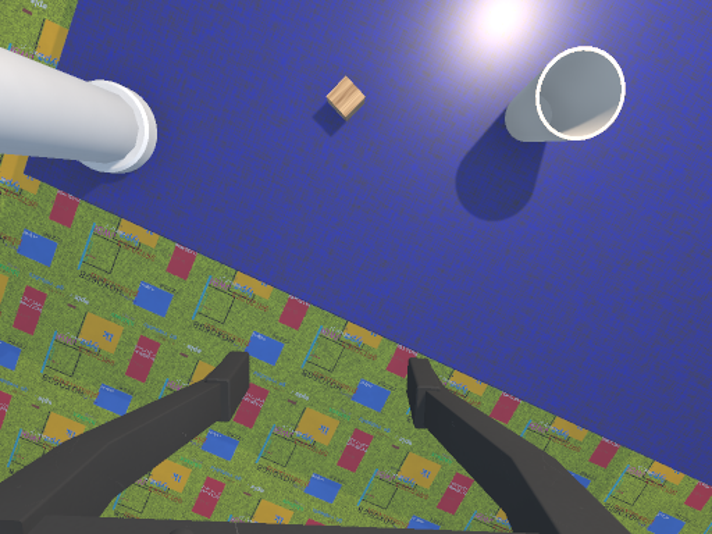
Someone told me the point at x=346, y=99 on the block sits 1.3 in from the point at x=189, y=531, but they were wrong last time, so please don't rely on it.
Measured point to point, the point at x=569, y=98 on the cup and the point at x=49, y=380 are 55.3 in apart.
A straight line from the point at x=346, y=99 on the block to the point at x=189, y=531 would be 15.5 in long.
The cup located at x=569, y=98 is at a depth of 15.4 in.
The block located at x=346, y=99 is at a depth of 15.7 in.
